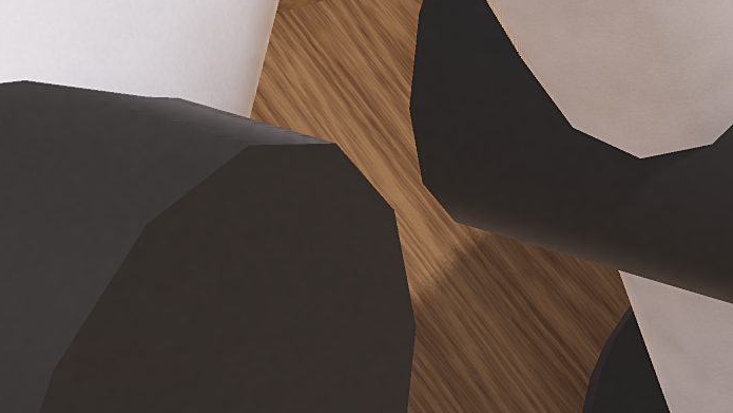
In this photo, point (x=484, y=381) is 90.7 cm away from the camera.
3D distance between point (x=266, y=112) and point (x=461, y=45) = 26.4 cm
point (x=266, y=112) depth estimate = 97.8 cm
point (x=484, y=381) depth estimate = 90.7 cm
